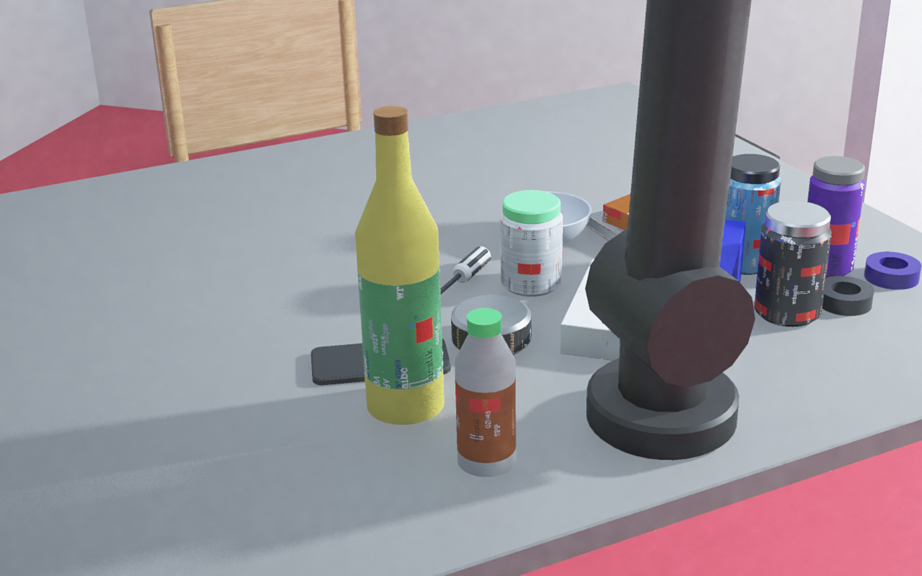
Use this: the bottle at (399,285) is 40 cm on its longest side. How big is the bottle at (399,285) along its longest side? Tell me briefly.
I'll go with the given 40 cm.
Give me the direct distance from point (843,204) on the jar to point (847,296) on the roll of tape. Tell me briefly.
Straight line: 13.9 cm.
